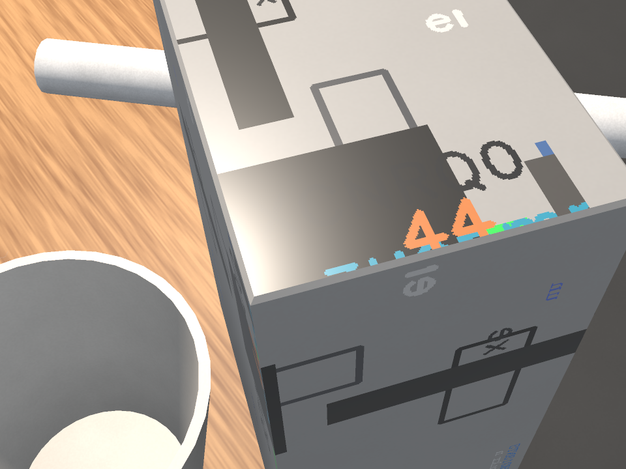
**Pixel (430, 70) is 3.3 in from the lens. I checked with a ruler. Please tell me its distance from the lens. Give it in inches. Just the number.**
3.3

